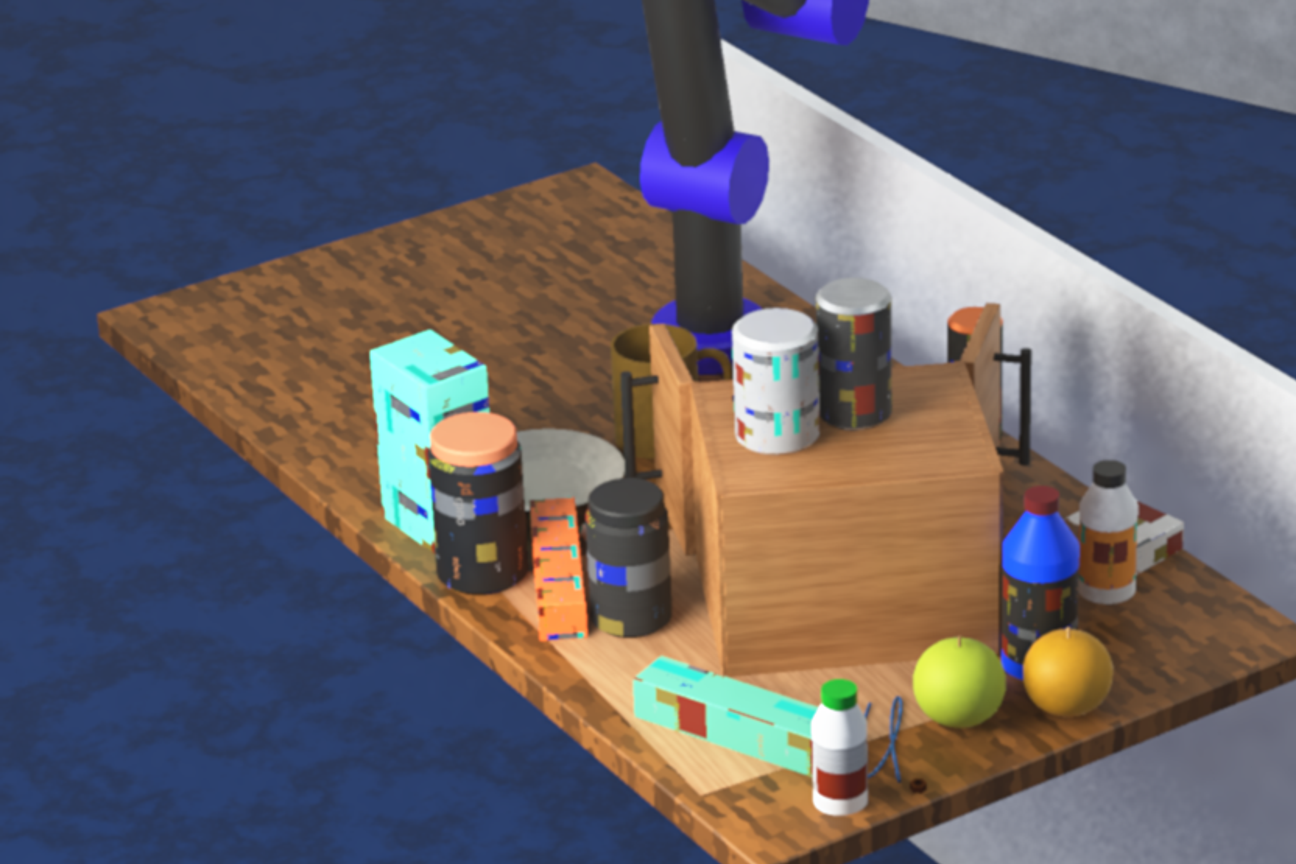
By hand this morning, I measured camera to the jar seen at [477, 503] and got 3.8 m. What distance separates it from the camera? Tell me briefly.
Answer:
The range from the camera to the jar seen at [477, 503] is 3.8 m.
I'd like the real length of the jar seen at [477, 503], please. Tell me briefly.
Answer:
The true length of the jar seen at [477, 503], not its pixel size, is 0.17 m.
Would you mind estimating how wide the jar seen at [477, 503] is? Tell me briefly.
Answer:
For the jar seen at [477, 503], the width is 0.08 m.
